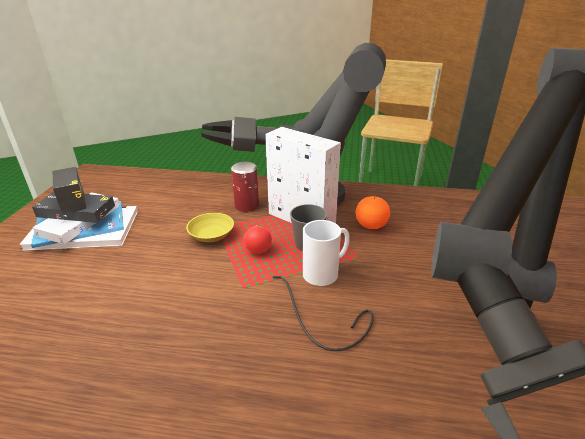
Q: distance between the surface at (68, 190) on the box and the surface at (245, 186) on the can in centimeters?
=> 40.5
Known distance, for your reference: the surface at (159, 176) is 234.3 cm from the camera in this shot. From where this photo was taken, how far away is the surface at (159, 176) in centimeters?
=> 234.3
